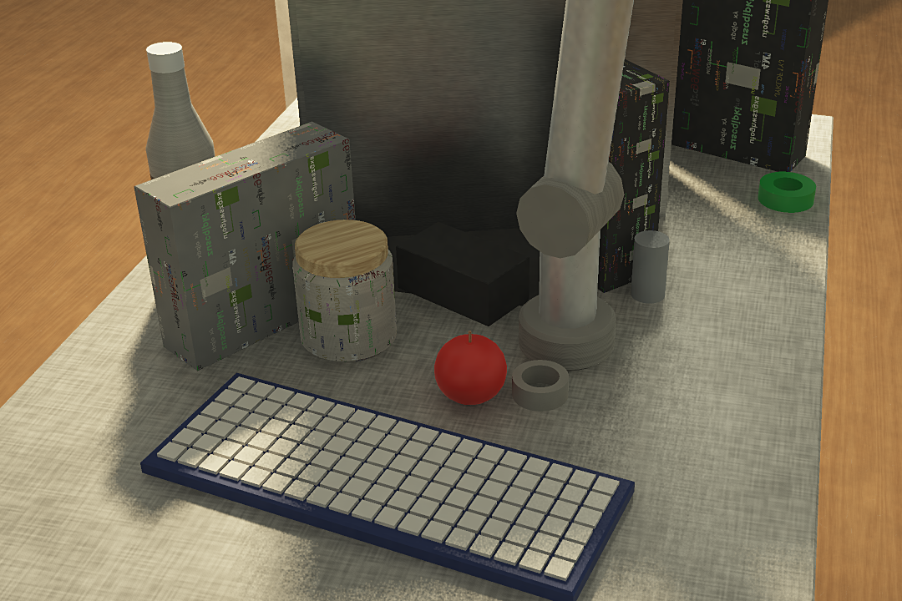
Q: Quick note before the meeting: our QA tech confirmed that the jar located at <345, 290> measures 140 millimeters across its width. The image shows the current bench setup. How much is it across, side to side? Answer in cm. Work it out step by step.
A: Real size ≈ 14.0 cm, as given
Answer: 14.0 cm
